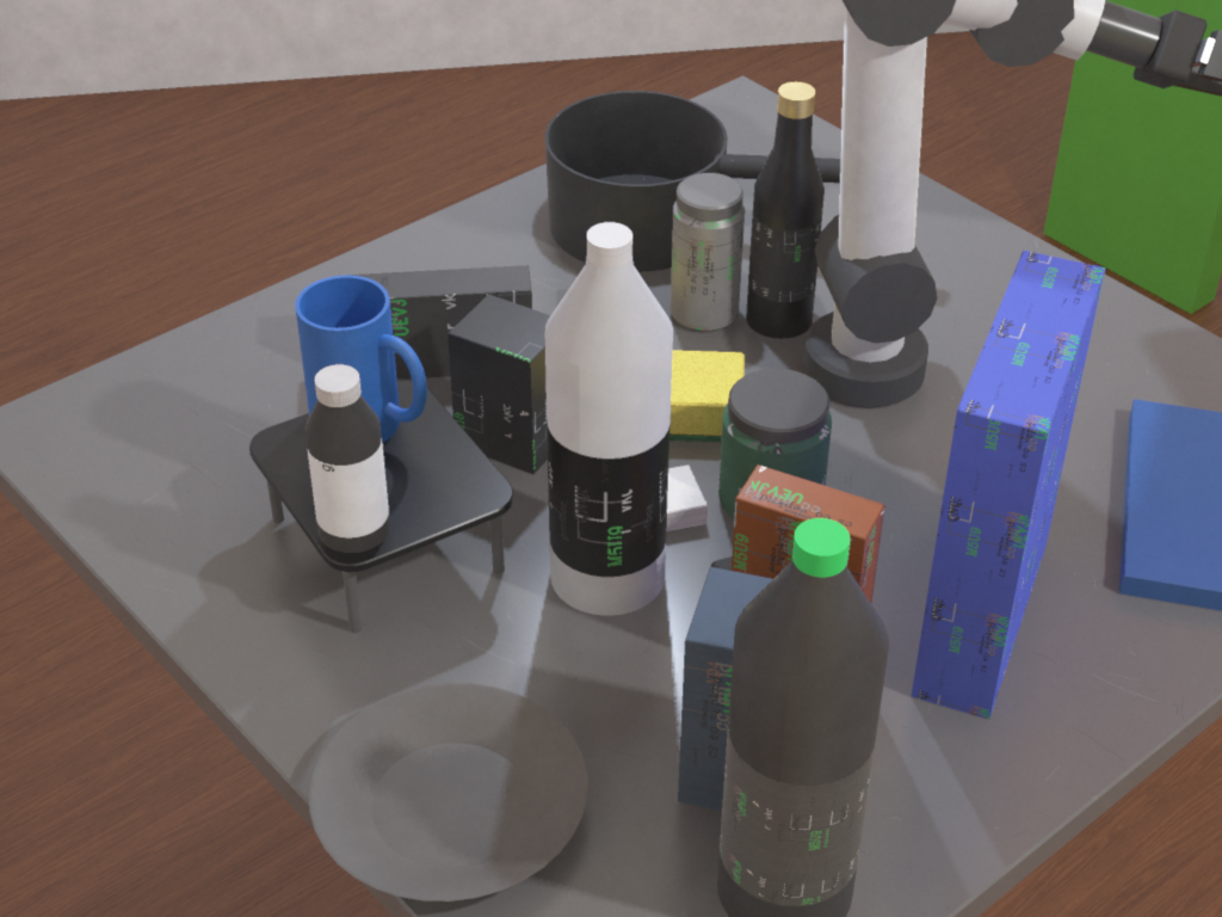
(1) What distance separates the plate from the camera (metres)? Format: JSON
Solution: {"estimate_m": 1.28}
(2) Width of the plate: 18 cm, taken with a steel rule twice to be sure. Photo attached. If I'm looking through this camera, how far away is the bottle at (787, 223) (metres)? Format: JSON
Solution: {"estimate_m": 1.55}
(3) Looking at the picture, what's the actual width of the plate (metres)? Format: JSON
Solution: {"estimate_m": 0.18}
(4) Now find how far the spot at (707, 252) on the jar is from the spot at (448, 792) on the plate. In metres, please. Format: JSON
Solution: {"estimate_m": 0.55}
